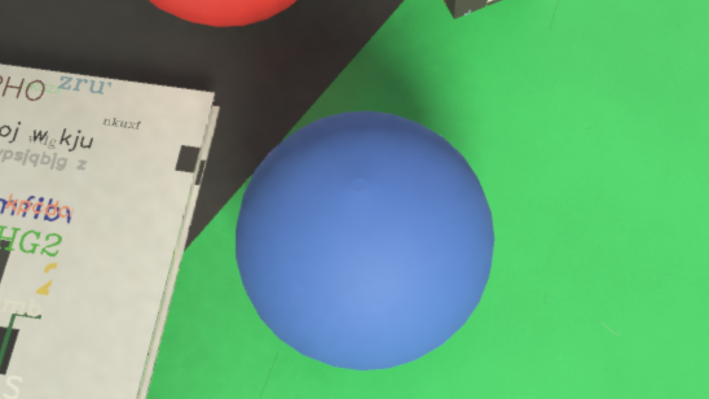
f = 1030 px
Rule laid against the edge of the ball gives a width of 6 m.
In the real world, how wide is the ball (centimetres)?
It looks closer to 6 cm, so I'd double-check that 6 m.
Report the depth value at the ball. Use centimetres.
23 cm
